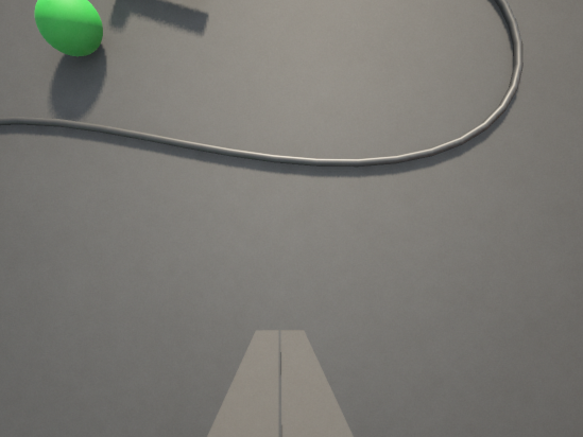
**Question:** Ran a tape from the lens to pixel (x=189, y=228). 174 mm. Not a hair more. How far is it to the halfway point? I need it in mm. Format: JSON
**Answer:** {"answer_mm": 87}

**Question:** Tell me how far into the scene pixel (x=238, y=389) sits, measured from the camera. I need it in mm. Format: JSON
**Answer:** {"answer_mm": 65}

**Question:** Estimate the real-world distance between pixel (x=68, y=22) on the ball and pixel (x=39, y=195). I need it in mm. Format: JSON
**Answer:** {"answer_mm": 89}

